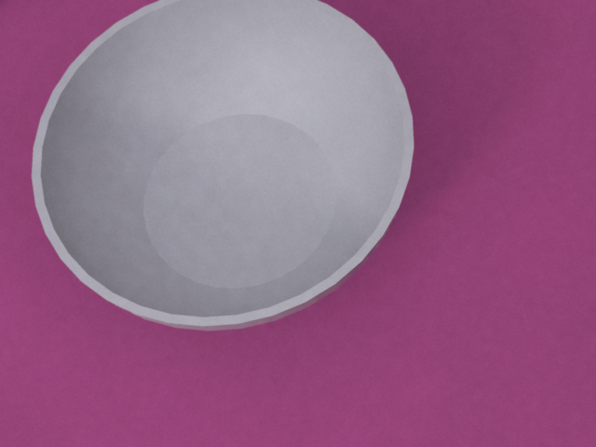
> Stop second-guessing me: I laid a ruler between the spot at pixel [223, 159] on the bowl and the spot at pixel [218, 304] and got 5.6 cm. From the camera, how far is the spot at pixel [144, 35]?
roughly 56.7 cm
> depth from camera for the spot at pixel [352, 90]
roughly 56.2 cm
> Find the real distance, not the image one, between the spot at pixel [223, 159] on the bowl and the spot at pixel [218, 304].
5.6 cm
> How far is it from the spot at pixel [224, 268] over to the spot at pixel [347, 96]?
roughly 6.9 cm
